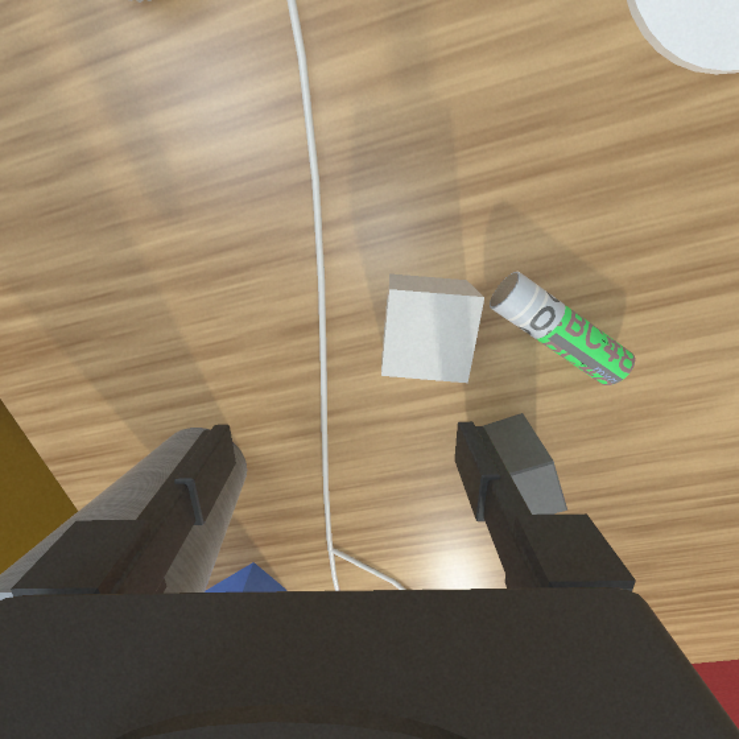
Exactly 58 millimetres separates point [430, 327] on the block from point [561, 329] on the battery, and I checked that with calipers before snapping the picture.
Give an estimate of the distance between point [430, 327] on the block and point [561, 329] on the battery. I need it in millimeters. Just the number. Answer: 58
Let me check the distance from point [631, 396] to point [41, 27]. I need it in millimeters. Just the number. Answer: 290
